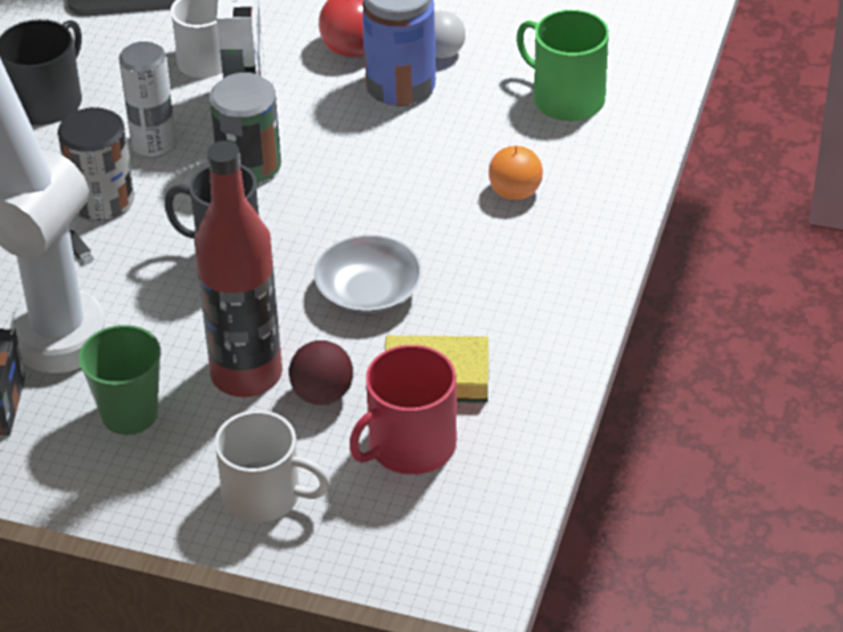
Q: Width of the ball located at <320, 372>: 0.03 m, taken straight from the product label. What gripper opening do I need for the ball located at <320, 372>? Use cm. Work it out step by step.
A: True size ≈ 3.0 cm (from the question)
There's nothing to calculate: the width is 3.0 cm.
